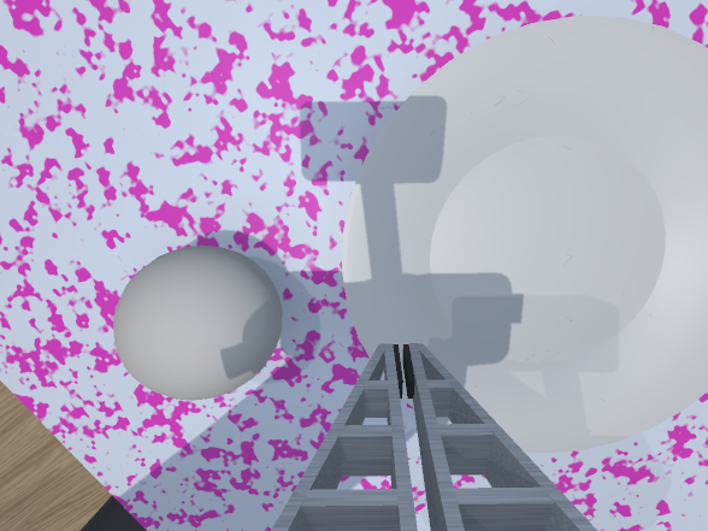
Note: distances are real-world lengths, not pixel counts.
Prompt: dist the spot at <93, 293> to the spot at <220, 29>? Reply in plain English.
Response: As the crow flies, the spot at <93, 293> to the spot at <220, 29> is 15.3 centimetres.

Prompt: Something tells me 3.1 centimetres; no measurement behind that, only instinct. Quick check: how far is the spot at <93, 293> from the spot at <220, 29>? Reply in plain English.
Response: In the real scene, the spot at <93, 293> and the spot at <220, 29> are separated by 15.3 centimetres, point to point.

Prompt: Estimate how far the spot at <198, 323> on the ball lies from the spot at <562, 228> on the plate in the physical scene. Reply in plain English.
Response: The direct distance between the spot at <562, 228> on the plate and the spot at <198, 323> on the ball works out to 16.8 centimetres.

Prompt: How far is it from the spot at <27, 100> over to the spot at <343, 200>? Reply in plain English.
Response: Between the spot at <27, 100> and the spot at <343, 200>, the distance is 16.5 centimetres.

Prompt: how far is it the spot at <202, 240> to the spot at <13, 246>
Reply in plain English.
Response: Measured in 3D, the distance from the spot at <202, 240> to the spot at <13, 246> is 10.5 centimetres.

